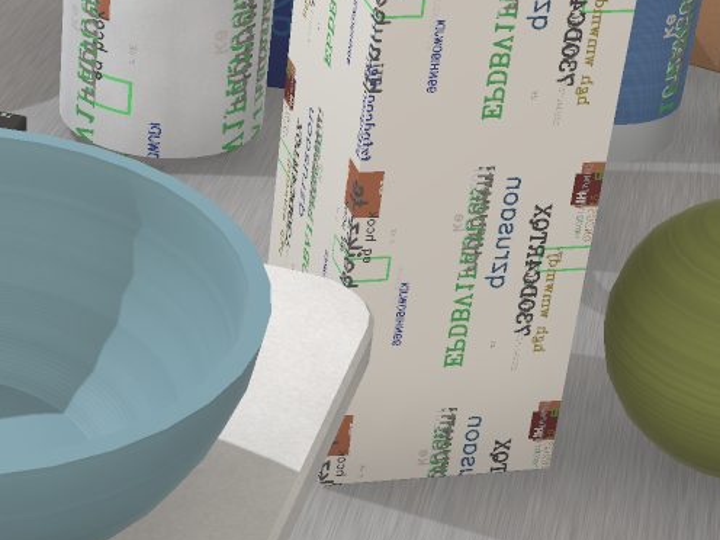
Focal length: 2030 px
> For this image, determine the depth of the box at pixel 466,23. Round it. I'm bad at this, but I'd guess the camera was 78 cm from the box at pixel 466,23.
Close to 49 cm.
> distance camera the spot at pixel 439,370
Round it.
Its depth is about 54 cm.
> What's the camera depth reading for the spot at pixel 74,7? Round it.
Depth: 69 cm.
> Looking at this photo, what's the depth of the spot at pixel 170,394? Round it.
It's roughly 29 cm from the lens.
